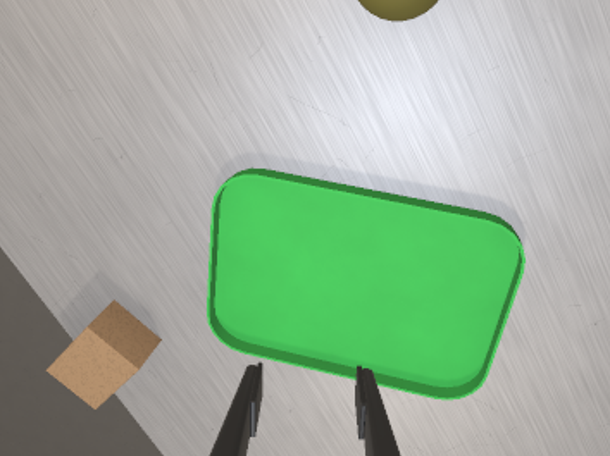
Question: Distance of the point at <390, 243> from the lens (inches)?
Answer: 16.8 inches

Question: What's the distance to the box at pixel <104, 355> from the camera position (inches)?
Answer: 19.6 inches

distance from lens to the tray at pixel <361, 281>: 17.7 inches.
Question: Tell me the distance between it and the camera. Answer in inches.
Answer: 17.7 inches

